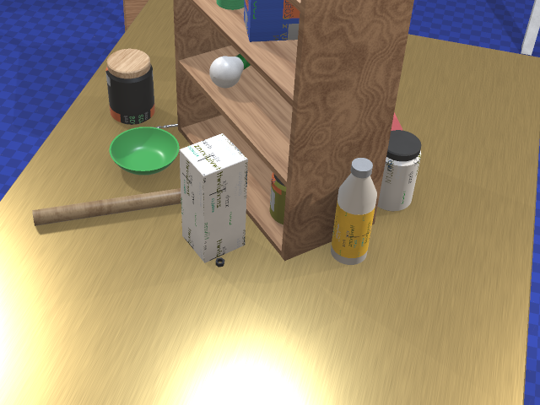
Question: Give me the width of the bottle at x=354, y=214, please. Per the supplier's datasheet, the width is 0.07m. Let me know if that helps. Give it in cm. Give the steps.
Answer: Actual size = 7.0 cm, as given
There's nothing to calculate: the width is 7.0 cm.
